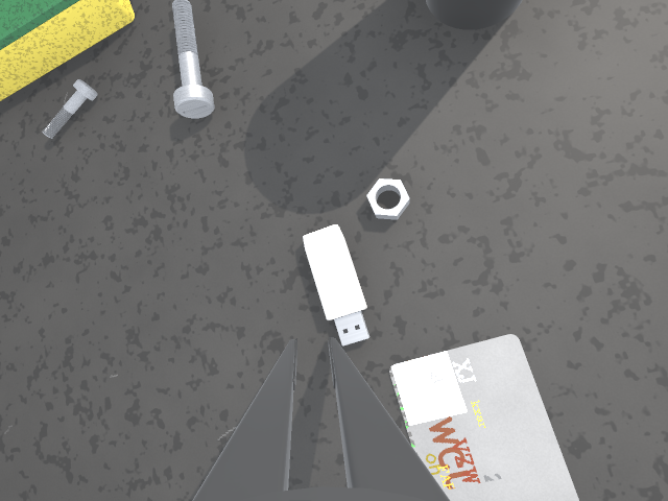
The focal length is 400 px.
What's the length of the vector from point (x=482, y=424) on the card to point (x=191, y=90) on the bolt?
Around 195 millimetres

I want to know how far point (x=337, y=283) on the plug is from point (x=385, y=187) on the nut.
Around 47 millimetres

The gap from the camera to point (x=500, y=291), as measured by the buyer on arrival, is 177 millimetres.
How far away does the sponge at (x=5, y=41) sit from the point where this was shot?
Around 209 millimetres

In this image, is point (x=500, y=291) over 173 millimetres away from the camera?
Yes

